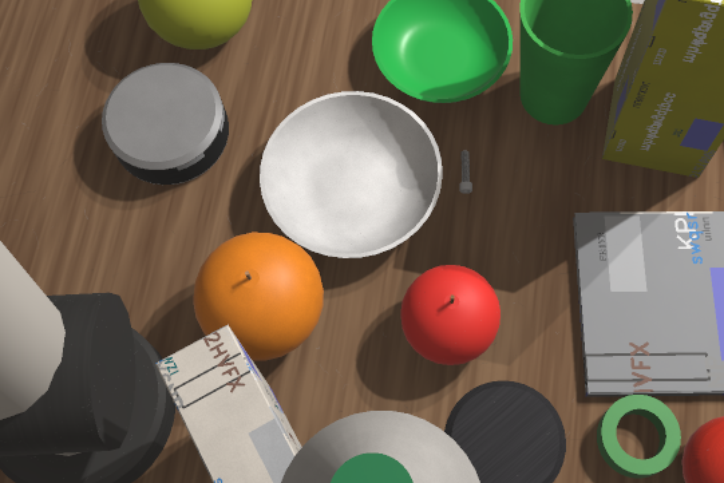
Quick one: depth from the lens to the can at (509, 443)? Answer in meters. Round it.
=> 0.53m
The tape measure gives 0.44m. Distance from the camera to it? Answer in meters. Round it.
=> 0.44m
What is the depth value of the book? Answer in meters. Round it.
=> 0.56m
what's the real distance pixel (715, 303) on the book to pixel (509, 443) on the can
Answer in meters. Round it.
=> 0.18m
